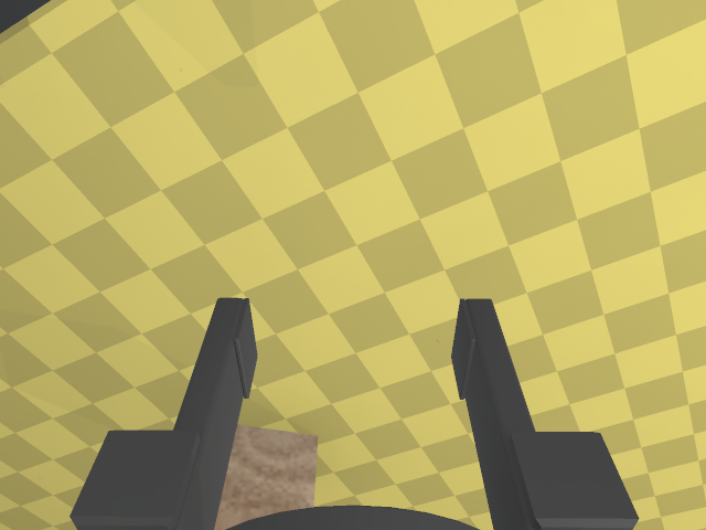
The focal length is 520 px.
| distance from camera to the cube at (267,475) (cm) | 21 |
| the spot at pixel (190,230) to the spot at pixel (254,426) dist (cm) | 10 |
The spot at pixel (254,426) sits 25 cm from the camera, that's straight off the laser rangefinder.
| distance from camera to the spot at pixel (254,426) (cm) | 25 |
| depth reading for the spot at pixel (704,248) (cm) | 19 |
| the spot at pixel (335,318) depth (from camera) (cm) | 21 |
